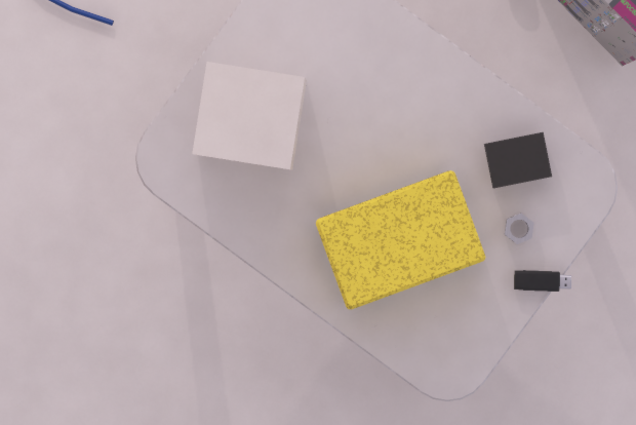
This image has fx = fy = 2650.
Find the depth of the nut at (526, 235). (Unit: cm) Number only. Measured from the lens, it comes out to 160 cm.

160

